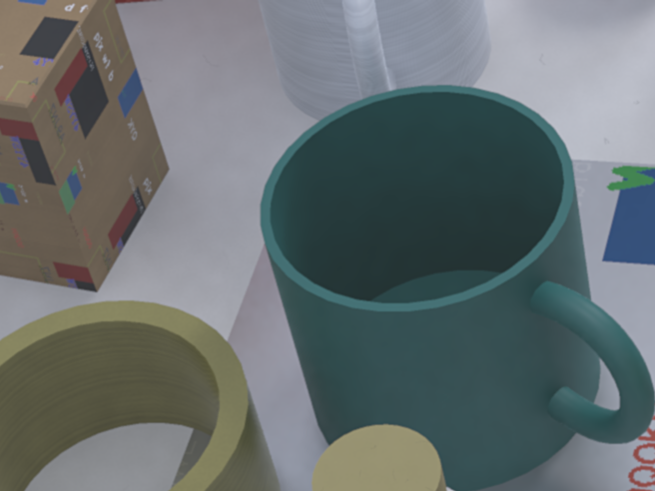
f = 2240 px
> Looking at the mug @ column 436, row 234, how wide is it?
~9 cm
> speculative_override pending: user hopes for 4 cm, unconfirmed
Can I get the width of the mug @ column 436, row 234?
~9 cm
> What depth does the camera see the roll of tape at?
~68 cm
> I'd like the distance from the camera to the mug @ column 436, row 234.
~70 cm
